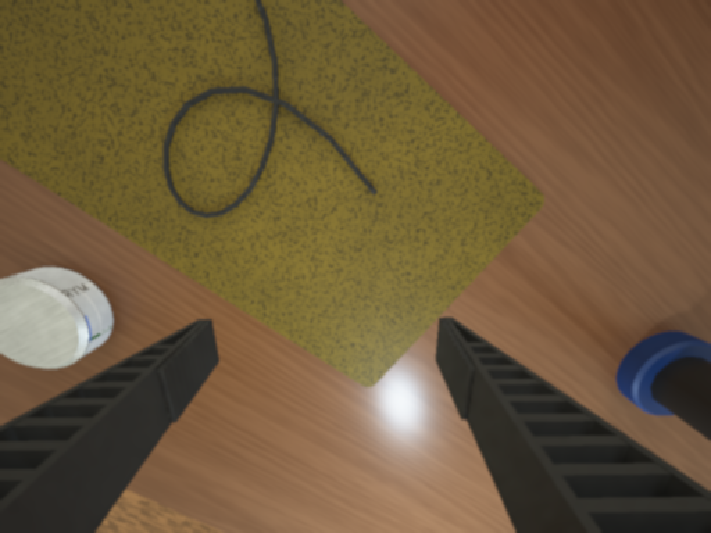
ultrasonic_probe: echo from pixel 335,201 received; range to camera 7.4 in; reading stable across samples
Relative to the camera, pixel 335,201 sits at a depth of 7.4 in.
